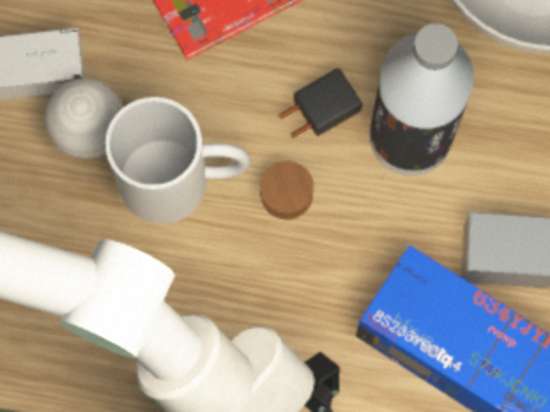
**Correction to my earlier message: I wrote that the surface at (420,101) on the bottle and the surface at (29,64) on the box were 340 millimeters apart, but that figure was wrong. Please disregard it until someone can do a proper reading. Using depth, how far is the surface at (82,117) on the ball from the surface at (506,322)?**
around 367 millimeters

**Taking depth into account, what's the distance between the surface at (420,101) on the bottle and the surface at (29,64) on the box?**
around 341 millimeters

